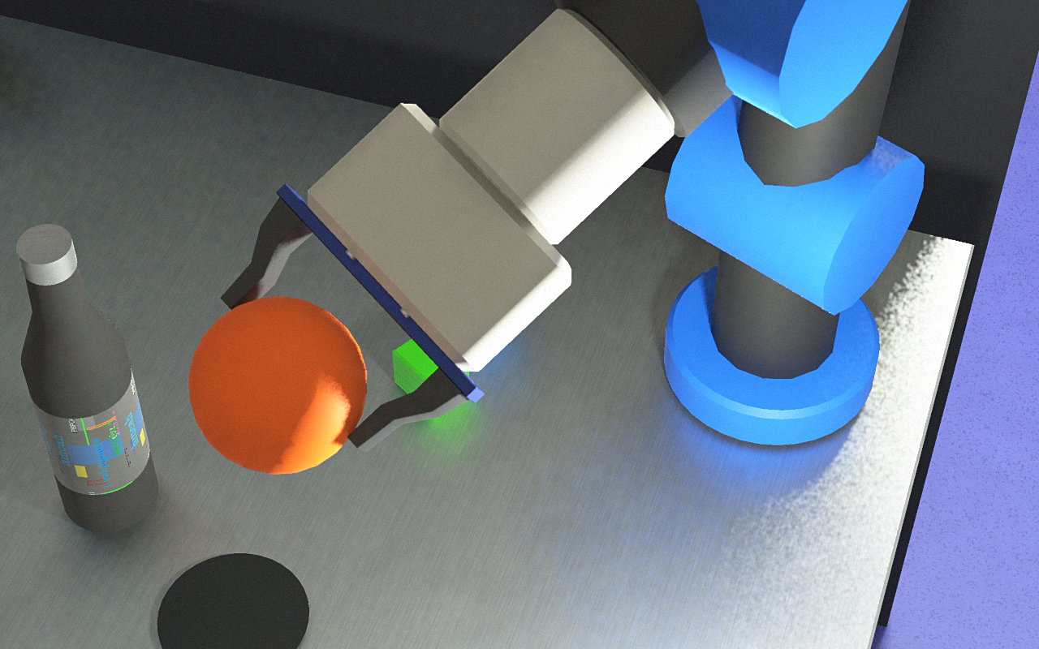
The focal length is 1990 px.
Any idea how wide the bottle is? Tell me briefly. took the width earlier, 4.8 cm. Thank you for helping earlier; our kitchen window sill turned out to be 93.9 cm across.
4.8 cm, as you mentioned.
